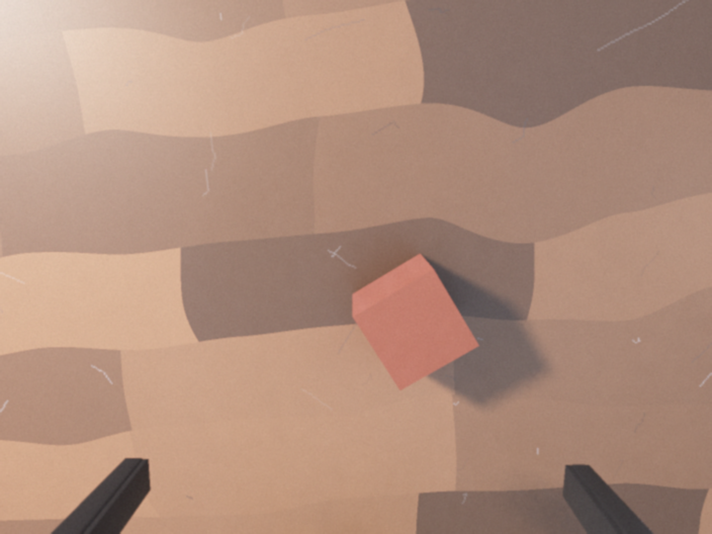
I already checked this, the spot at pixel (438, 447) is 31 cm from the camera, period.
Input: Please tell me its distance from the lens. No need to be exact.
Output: 31 cm
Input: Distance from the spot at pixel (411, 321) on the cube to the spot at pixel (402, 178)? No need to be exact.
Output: 9 cm
